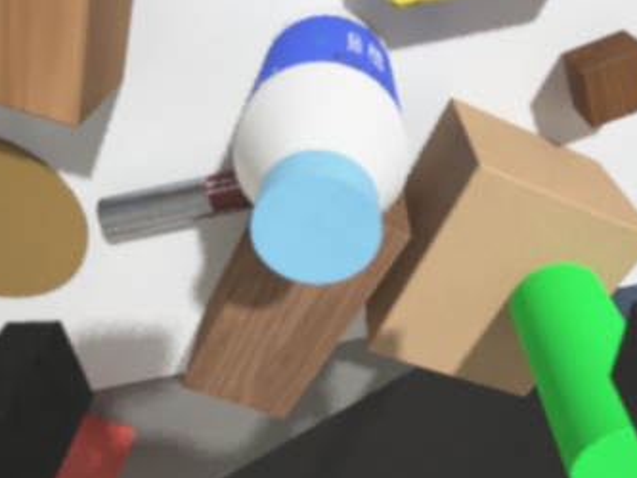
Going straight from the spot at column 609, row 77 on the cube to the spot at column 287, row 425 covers 26 cm.
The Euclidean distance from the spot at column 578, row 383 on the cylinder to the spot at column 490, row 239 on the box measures 6 cm.
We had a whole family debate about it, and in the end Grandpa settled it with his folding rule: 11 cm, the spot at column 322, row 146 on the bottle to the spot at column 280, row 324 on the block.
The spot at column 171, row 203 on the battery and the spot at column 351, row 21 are 10 cm apart.
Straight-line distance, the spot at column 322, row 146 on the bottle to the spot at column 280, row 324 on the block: 11 cm.
